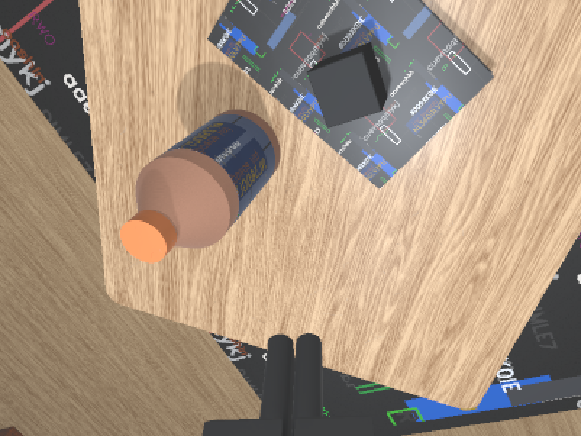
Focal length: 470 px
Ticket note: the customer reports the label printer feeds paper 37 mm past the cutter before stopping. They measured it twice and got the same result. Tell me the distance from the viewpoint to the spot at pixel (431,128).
Estimated at 358 mm.

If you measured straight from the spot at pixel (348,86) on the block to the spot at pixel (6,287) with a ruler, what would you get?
About 1738 mm apart.

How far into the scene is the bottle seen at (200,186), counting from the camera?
The camera is 314 mm from the bottle seen at (200,186).

